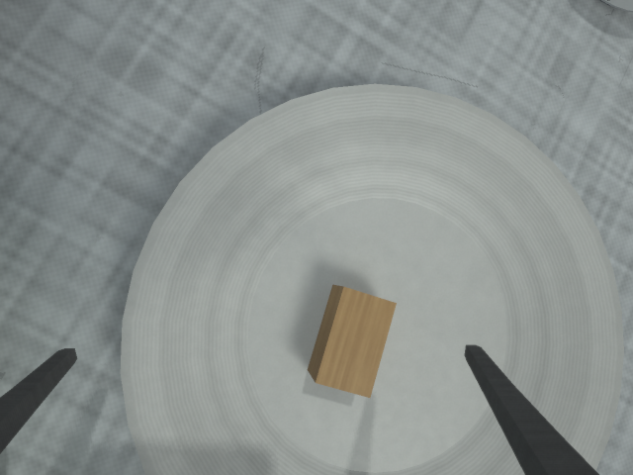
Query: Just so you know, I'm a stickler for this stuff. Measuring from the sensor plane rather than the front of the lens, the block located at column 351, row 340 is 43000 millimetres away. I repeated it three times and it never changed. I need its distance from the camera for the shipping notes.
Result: 43000 millimetres can't be right. It looks like about 152 millimetres.
